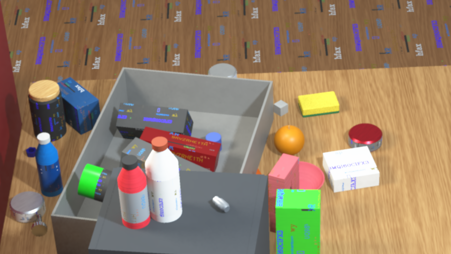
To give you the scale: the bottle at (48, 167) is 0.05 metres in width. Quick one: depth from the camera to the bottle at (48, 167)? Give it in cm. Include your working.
Physical size = 5.0 cm, as given
Edge pixels: (37, 166), (58, 163)
Size in the image = √((58 - 37)² + (166 - 163)²) = 21 px
Focal length ≈ 1320 px
Distance = focal length · physical size / size in the image = 1320 · 5.0 / 21 = 314.3 cm
